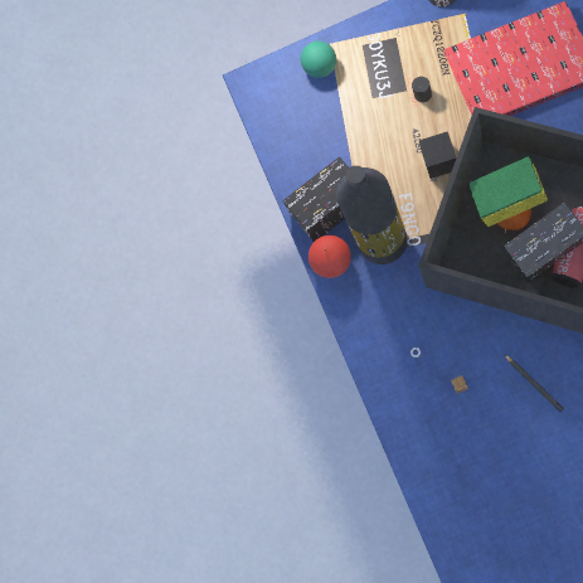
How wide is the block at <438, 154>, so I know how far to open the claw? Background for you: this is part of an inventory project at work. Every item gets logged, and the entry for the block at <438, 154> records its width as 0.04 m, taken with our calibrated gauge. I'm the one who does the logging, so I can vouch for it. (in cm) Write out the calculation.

Physical span ~ 4.0 cm (from the question)
No estimate is needed, so the answer is 4.0 cm.
